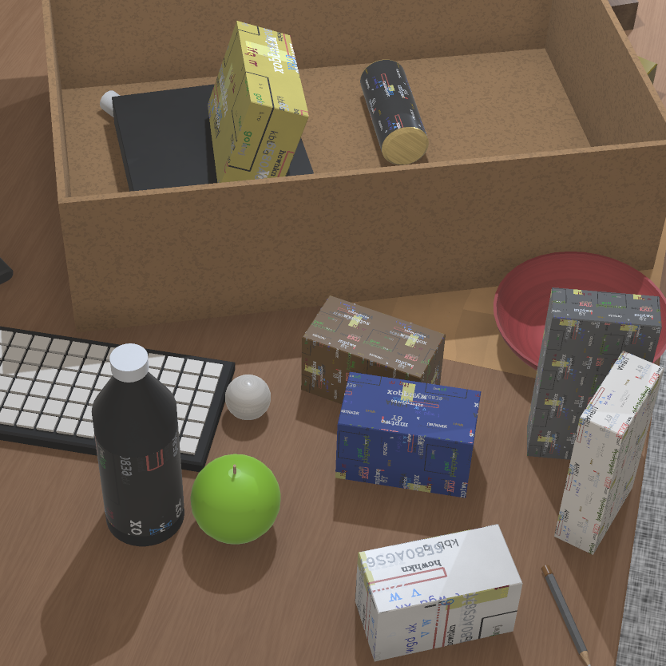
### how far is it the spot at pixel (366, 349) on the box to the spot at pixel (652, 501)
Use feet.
about 3.2 feet

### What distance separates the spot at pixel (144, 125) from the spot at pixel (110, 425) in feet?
about 1.7 feet

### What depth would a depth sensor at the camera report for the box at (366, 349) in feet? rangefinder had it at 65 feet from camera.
It looks closer to 4.6 feet, so I'd double-check that 65 feet.

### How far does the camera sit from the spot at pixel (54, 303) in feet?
about 5 feet

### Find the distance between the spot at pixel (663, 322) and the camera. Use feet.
about 4.9 feet

